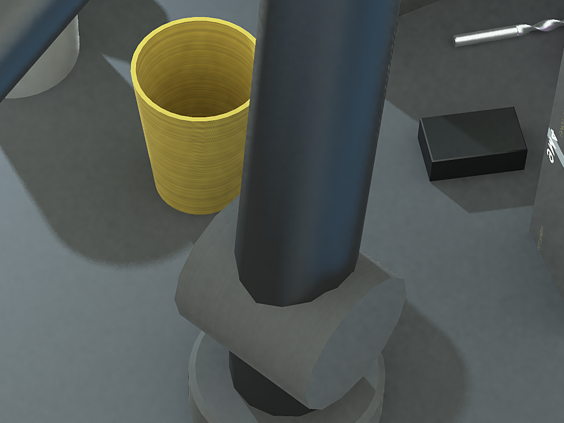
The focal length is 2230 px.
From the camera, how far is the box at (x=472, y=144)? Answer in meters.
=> 1.41 m
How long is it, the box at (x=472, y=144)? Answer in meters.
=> 0.06 m
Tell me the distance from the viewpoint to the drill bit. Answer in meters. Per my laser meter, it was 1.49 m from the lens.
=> 1.49 m
